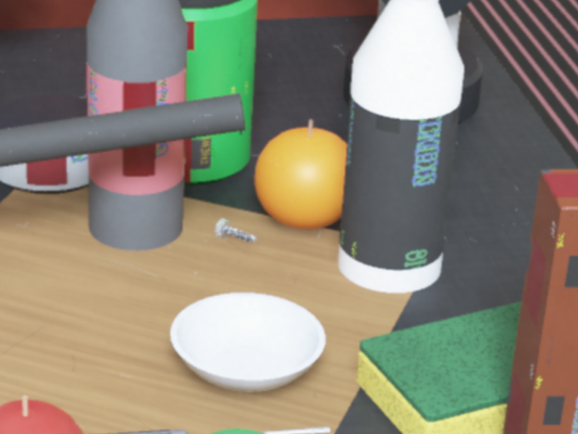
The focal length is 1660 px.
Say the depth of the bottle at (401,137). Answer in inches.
37.2 in.

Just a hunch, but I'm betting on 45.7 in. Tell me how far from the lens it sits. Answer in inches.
37.2 in.

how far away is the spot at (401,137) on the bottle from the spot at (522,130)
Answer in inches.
10.6 in.

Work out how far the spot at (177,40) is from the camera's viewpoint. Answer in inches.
38 in.

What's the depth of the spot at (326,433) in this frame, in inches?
34.4 in.

